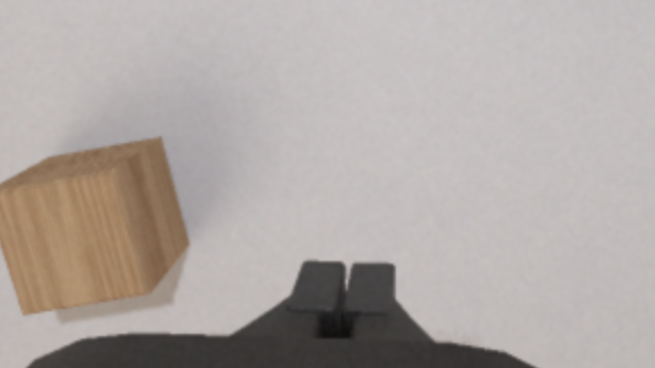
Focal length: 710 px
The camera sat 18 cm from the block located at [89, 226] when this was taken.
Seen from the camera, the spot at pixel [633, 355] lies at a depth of 20.9 cm.
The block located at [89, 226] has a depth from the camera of 18 cm.
